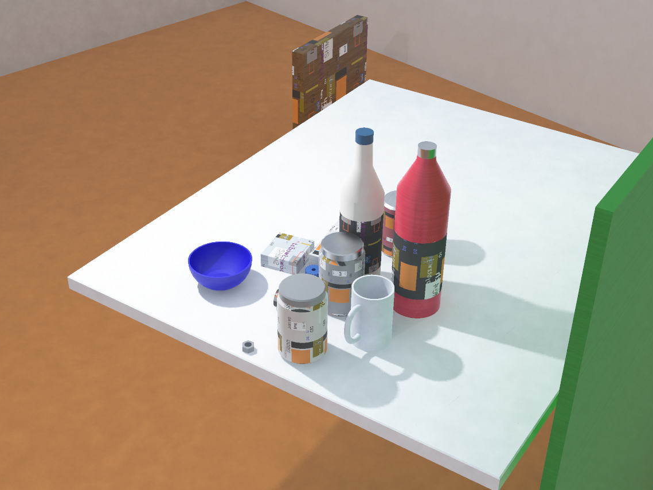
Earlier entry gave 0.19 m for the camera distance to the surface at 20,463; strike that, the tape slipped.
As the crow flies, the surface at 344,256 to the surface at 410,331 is 0.17 m.
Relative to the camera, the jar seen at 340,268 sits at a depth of 1.58 m.
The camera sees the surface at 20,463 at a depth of 2.57 m.
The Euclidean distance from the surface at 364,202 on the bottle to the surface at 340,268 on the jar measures 0.12 m.
